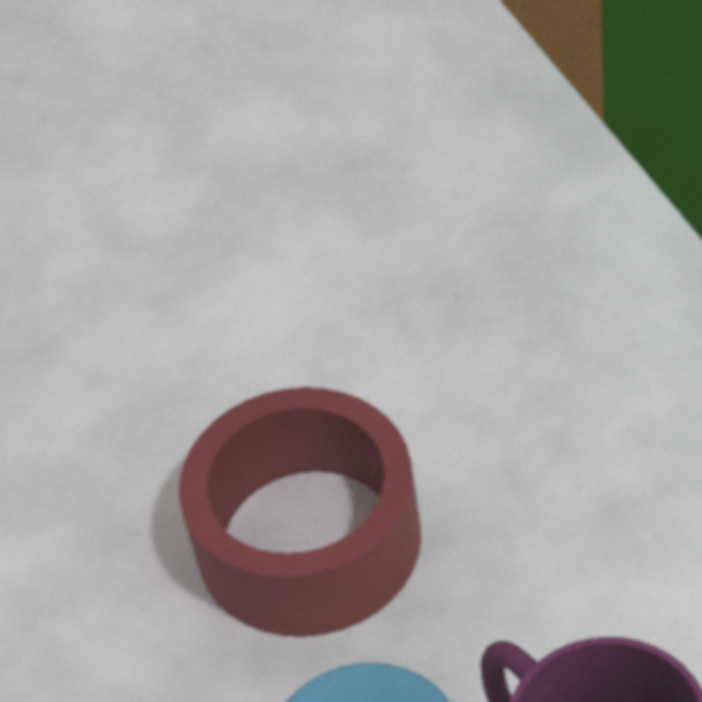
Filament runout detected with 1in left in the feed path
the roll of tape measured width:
3.8in
